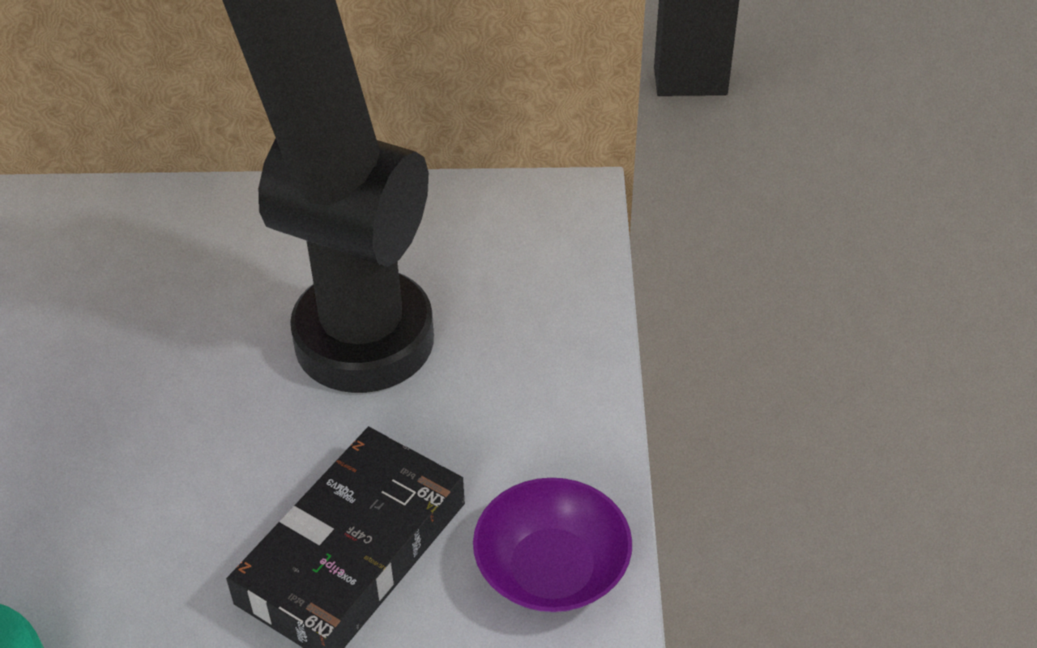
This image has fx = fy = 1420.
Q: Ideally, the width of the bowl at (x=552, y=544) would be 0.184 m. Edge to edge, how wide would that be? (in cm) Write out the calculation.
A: Distance ≈ 98.9 cm
Edges: (473, 544), (632, 544)
Size in the image = 632 - 473 = 159 px
Physical size = distance × size in the image / focal length = 98.9 × 159 / 1420 = 11.1 cm
